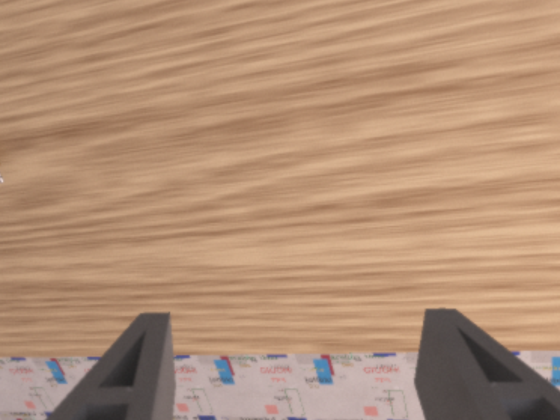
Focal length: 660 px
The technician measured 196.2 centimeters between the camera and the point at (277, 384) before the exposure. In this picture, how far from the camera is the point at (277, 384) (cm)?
196.2

